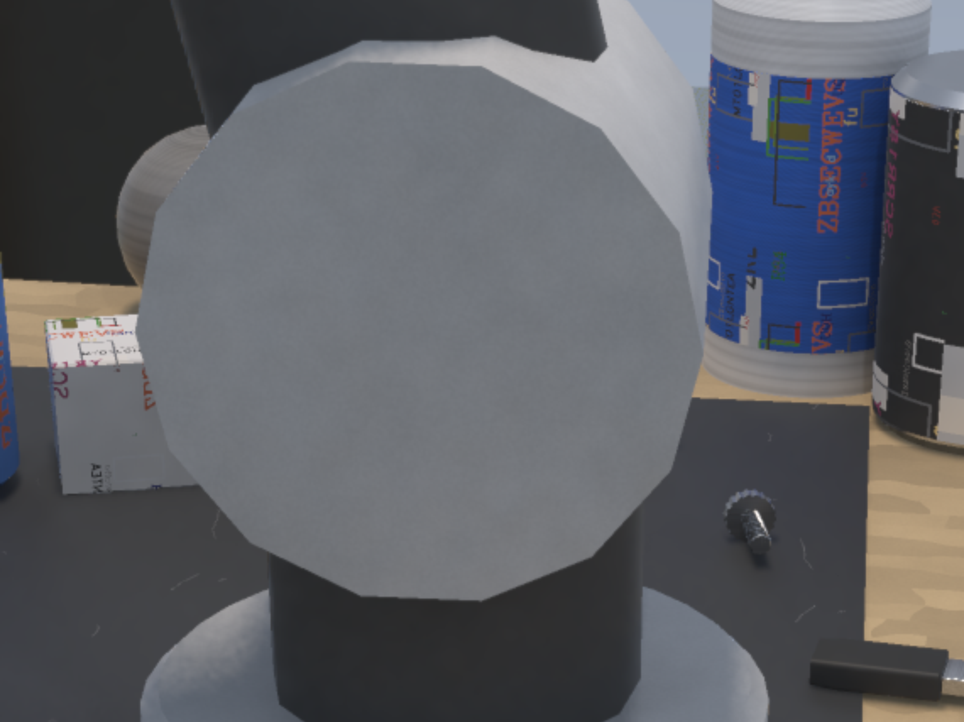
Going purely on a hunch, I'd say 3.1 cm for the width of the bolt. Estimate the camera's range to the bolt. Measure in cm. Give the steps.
Physical span ≈ 1.4 cm
Endpoints: (725, 516), (773, 525)
Span in the image = √((773 - 725)² + (525 - 516)²) = 49 px
Focal length ≈ 2620 px
Distance = focal length × physical span / span in the image = 2620 × 1.4 / 49 = 74.9 cm
